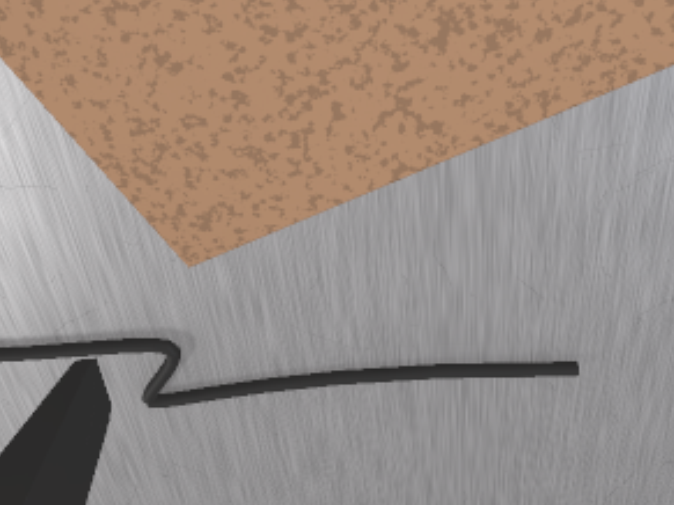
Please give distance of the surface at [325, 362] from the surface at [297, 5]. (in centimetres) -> 22.9cm.
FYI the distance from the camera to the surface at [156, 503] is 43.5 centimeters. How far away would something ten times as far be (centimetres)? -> 435cm.
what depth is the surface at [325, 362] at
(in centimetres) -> 36.2cm.
